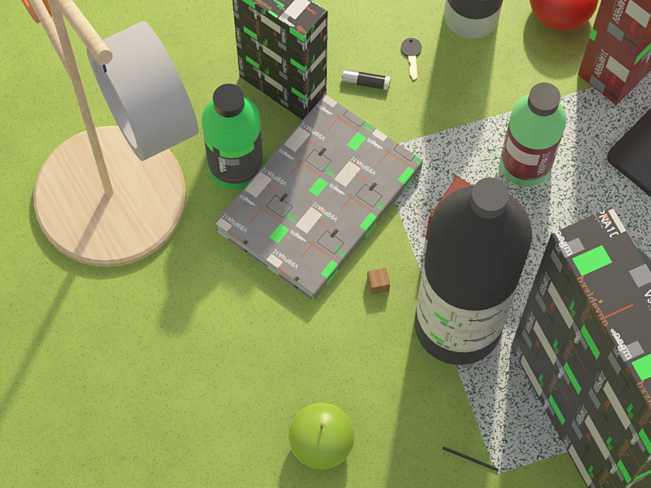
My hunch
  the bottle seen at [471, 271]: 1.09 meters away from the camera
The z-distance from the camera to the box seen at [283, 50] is 1.54 meters.
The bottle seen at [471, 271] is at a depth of 1.33 meters.
